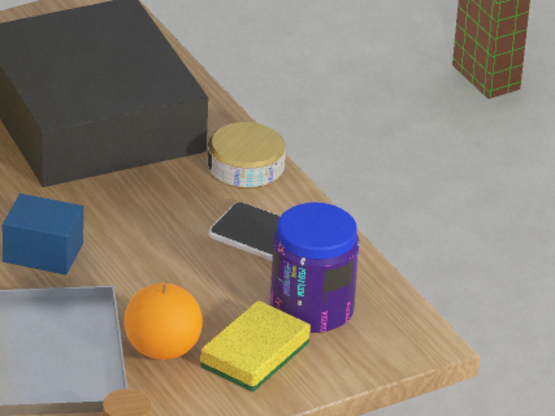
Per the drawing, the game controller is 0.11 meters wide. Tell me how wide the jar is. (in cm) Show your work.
Depth: about 324.0 cm
Opposite edges: (271, 264), (356, 270)
Span in pixels = sqrt((356 - 271)^2 + (270 - 264)^2) = 85 px
Focal length: about 3170 px
True span = depth * span in pixels / focal length = 324.0 * 85 / 3170 = 8.7 cm
